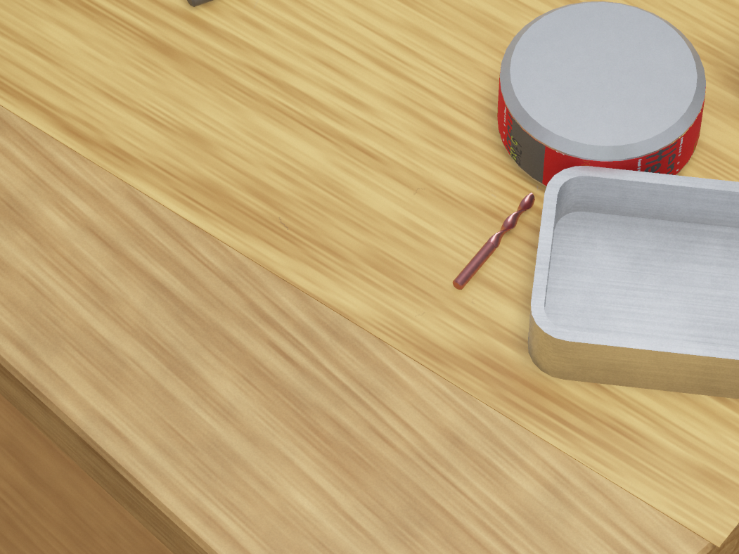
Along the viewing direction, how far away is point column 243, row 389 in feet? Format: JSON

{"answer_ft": 4.1}

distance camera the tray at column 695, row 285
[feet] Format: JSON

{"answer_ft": 4.1}

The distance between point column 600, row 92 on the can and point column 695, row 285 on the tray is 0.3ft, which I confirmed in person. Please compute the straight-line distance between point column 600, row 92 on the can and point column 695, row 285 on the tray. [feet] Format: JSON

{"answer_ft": 0.3}

